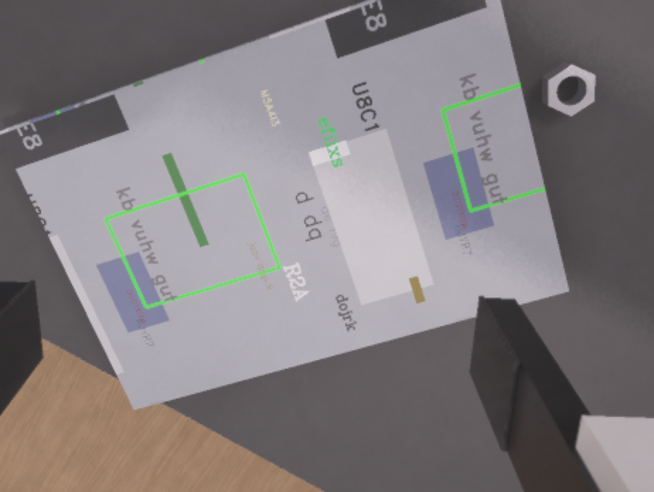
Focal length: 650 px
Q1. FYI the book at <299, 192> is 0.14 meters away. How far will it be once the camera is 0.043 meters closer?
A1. 0.097 meters.

